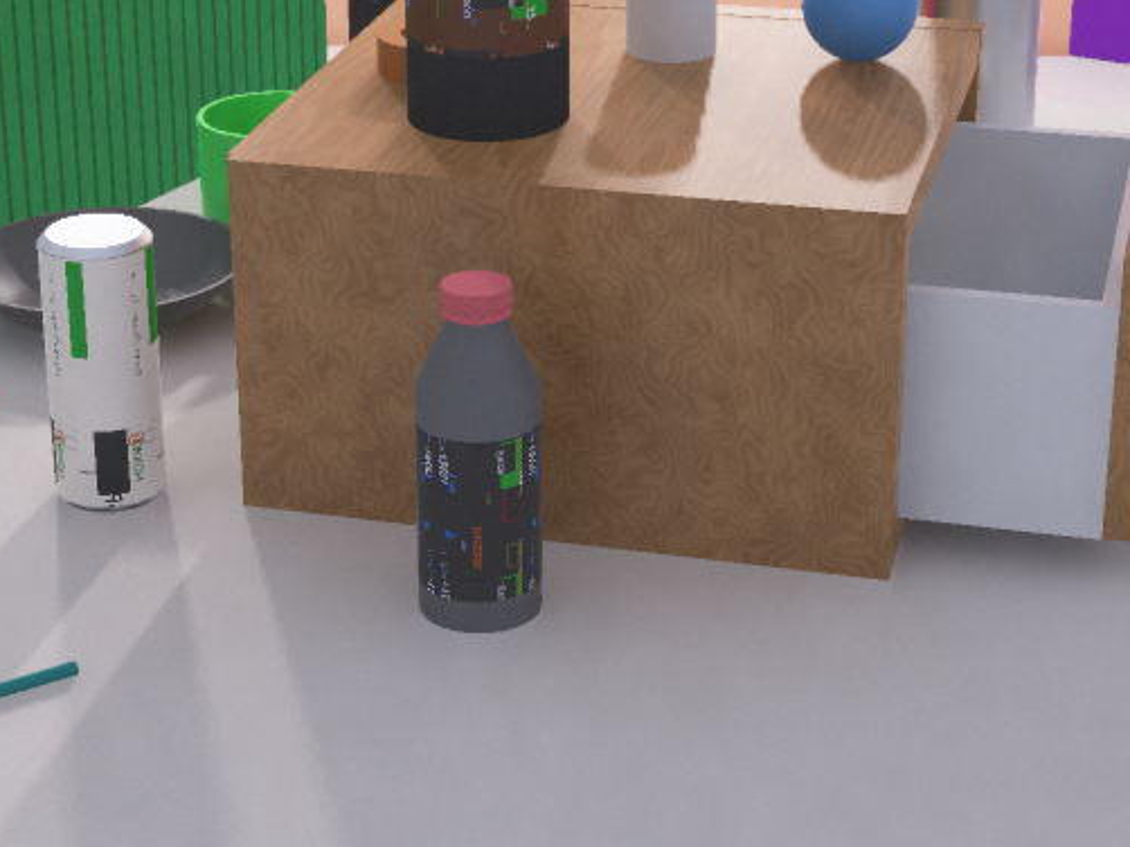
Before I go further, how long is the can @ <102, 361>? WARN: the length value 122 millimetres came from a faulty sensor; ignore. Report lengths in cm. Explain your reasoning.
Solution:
Distance: about 132.1 cm
Edges: (93, 214), (111, 511)
Size in the image = sqrt((111 - 93)^2 + (511 - 214)^2) = 298 px
Focal length: about 2820 px
True size = distance * size in the image / focal length = 132.1 * 298 / 2820 = 14.0 cm
